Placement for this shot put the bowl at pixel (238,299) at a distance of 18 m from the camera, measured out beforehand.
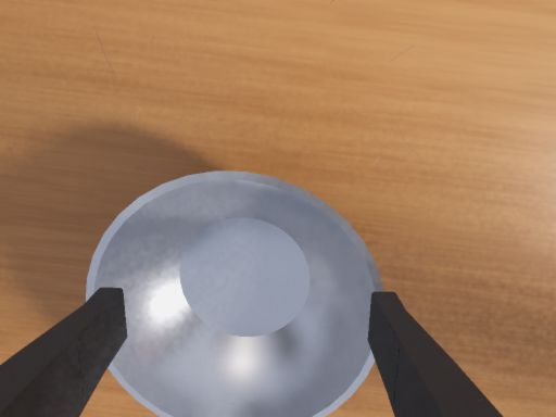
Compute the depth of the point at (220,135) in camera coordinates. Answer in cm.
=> roughly 16.8 centimeters
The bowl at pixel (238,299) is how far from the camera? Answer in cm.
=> That 18 m doesn't fit this picture. I'd estimate 18.4 centimeters.
